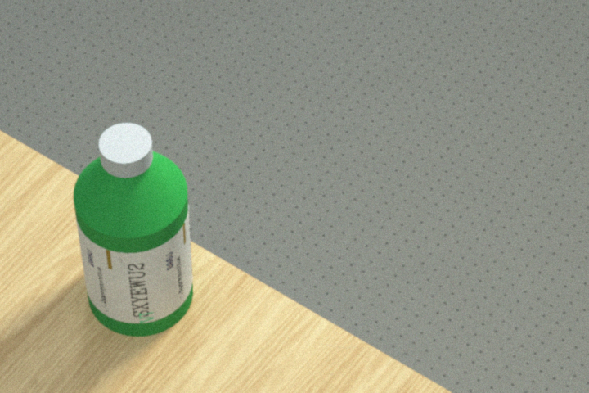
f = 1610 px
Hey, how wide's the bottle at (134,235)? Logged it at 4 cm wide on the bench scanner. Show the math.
Actual size = 4.0 cm (your figure)
There's nothing to calculate: the width is 4.0 cm.
